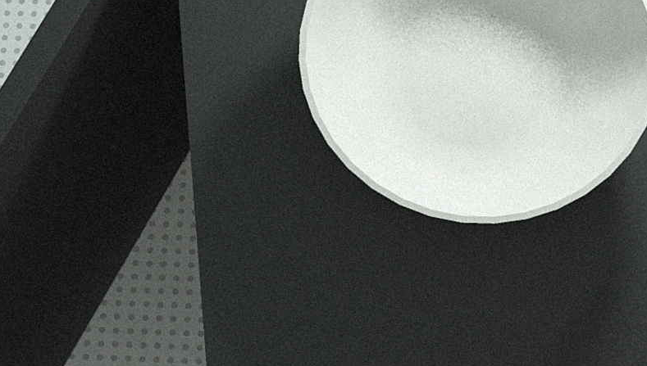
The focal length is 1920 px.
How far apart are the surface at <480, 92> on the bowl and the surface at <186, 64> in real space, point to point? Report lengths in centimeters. roughly 13.2 cm
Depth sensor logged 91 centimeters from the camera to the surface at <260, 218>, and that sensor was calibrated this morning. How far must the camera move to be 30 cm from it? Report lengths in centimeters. 61 cm
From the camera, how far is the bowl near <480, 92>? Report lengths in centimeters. roughly 92.4 cm
